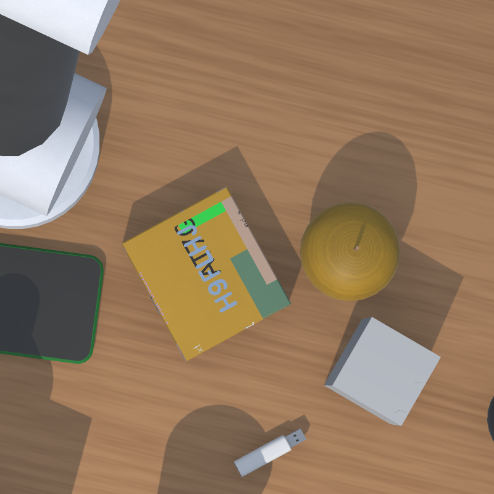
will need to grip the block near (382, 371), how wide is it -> 0.06 m
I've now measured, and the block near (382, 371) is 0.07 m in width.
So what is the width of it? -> 0.07 m
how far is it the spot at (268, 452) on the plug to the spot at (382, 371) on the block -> 0.12 m
